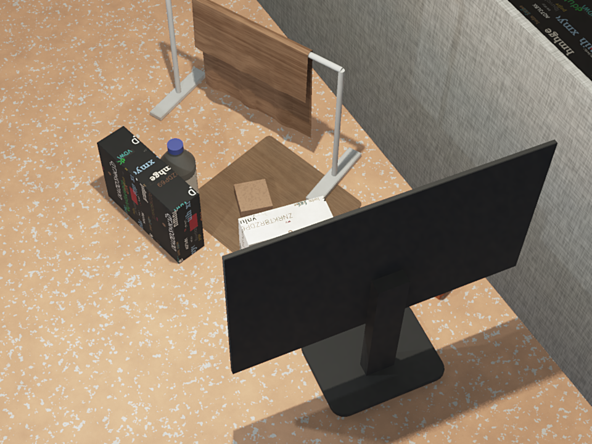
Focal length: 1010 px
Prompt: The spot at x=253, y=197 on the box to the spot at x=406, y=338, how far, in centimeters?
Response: 42 centimeters.

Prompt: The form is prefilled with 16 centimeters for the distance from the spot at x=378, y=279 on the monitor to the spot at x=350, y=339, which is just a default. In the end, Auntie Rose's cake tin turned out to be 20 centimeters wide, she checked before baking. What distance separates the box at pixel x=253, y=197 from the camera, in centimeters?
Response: 198 centimeters.

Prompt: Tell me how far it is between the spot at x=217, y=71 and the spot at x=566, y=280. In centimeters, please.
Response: 86 centimeters.

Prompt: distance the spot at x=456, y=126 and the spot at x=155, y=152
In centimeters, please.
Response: 70 centimeters.

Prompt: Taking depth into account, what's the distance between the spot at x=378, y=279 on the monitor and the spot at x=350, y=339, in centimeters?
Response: 28 centimeters.

